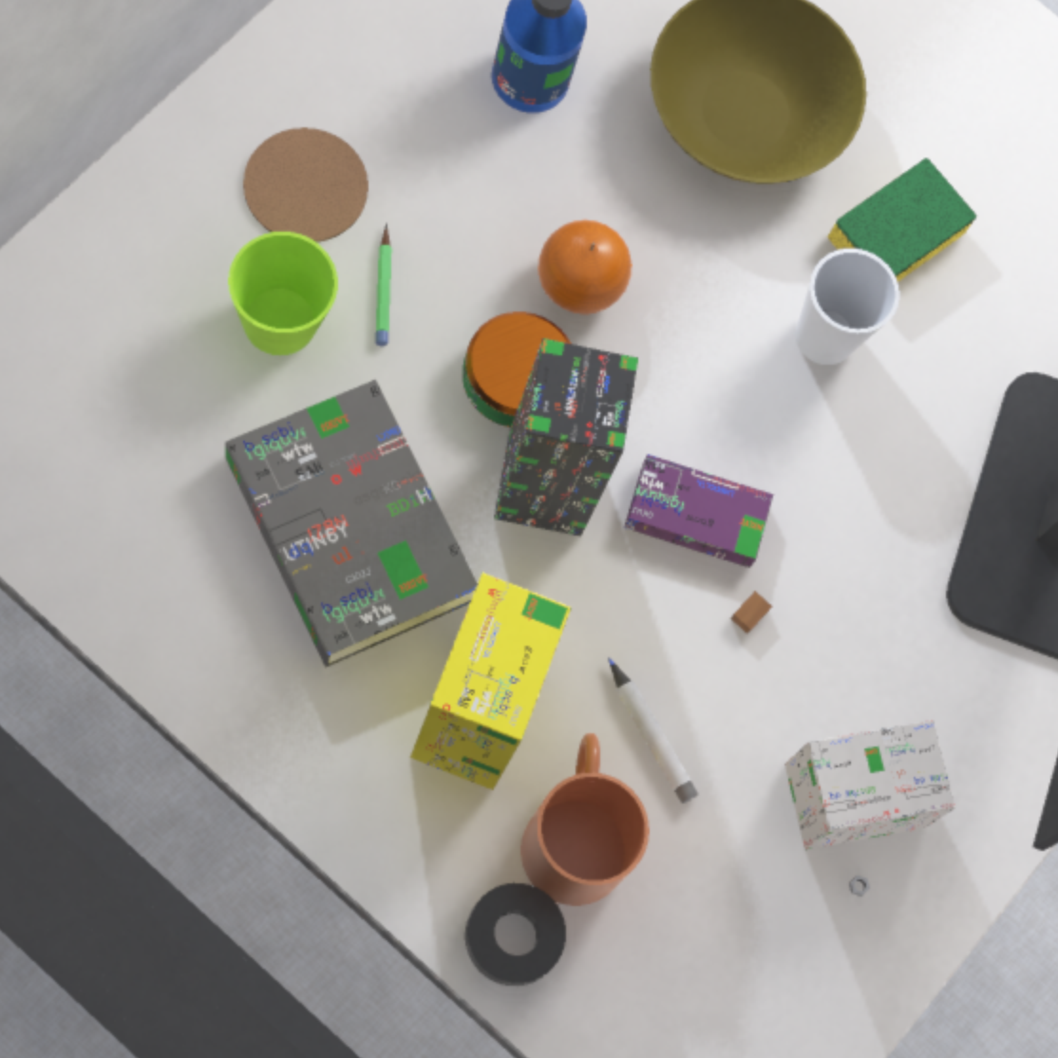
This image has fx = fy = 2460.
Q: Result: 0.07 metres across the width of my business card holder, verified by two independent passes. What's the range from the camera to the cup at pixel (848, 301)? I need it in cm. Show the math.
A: Real size: about 9.3 cm
Endpoints: (797, 347), (882, 262)
Size in pixels = sqrt((882 - 797)^2 + (347 - 262)^2) = 120 px
Depth = focal length * real size / size in pixels = 2460 * 9.3 / 120 = 190.7 cm
